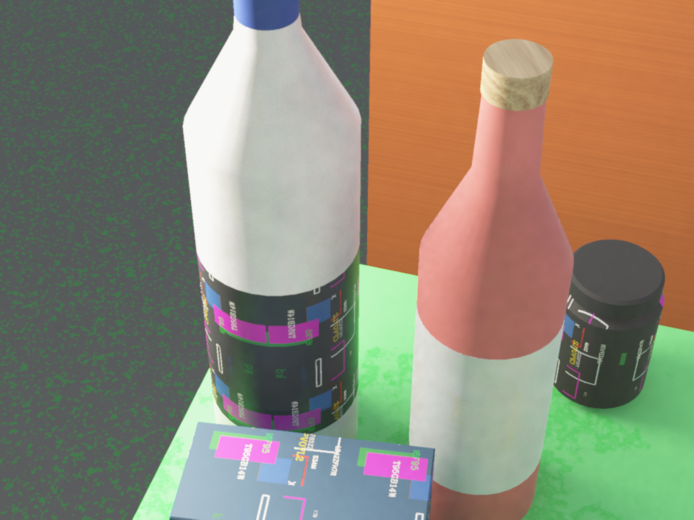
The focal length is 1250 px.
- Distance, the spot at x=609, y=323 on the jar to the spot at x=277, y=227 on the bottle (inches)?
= 9.1
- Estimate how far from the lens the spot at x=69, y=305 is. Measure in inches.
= 79.9
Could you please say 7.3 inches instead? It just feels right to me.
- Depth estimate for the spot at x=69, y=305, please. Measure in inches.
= 79.9
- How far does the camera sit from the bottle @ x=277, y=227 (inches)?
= 24
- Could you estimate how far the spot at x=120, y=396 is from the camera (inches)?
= 74.4
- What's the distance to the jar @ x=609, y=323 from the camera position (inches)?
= 28.8
